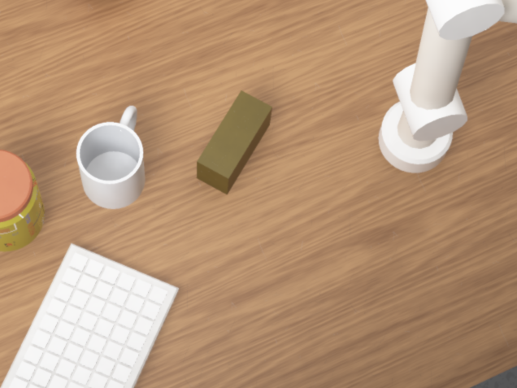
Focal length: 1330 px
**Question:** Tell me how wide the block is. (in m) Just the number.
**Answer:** 0.05

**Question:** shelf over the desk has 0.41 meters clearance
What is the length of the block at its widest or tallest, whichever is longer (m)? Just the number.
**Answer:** 0.11

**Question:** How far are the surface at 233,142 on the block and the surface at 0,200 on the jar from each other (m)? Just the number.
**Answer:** 0.27

